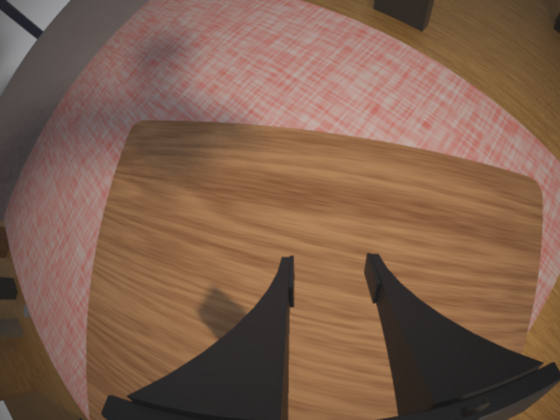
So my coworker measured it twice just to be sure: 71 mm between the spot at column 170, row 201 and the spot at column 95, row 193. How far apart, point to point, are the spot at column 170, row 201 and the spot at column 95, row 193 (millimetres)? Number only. 71
